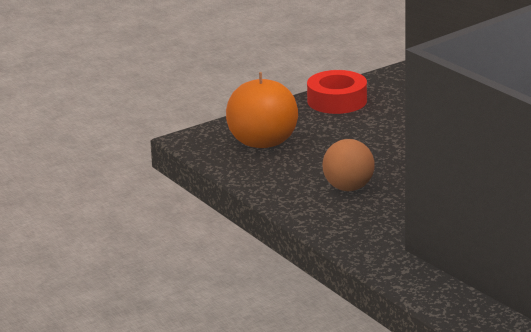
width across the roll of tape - 0.05 metres
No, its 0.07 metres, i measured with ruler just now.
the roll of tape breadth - 0.07 metres
